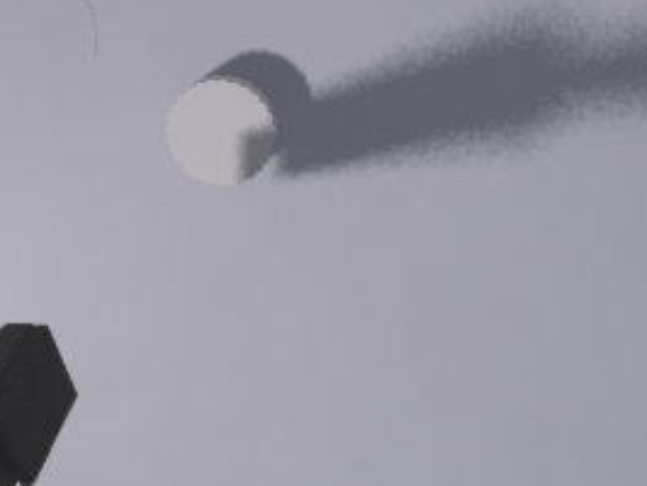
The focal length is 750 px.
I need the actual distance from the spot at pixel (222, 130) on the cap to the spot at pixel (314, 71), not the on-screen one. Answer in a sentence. The distance from the spot at pixel (222, 130) on the cap to the spot at pixel (314, 71) is 2.6 centimeters.
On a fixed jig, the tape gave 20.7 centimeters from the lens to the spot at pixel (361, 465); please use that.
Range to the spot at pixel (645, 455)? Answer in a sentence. The spot at pixel (645, 455) is at a depth of 21 centimeters.
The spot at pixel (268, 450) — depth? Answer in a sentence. The distance from the camera to the spot at pixel (268, 450) is 20.5 centimeters.
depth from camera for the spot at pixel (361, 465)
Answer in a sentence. In camera coordinates, the spot at pixel (361, 465) has a depth of 20.7 centimeters.
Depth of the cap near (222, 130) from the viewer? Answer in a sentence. The range from the camera to the cap near (222, 130) is 16.7 centimeters.
